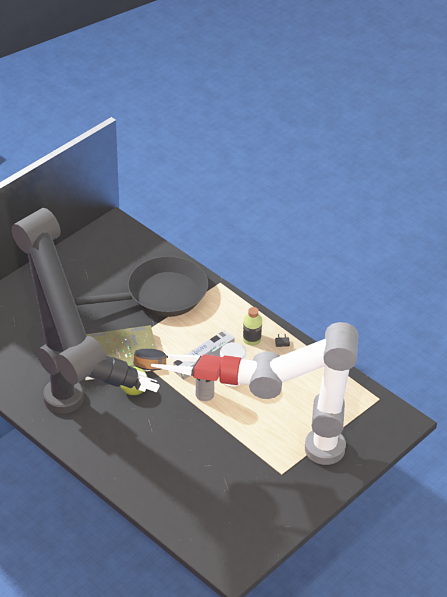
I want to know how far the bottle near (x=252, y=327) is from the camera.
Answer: approximately 4.24 meters
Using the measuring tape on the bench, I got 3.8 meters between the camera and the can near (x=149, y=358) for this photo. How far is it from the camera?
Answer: 3.8 meters
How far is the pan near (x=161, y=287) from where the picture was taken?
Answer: approximately 4.46 meters
